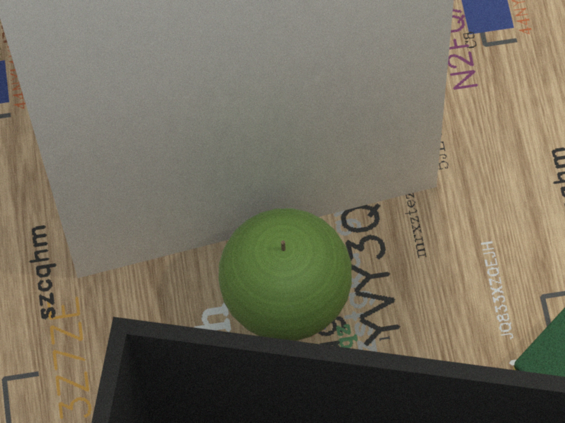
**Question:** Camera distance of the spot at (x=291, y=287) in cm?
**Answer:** 121.2 centimetres

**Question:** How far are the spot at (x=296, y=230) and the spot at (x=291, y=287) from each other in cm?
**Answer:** 3.6 centimetres

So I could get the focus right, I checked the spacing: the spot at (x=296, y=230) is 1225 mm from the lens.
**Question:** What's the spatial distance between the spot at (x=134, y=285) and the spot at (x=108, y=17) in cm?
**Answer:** 30 centimetres

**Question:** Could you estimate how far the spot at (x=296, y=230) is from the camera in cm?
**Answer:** 122.5 centimetres

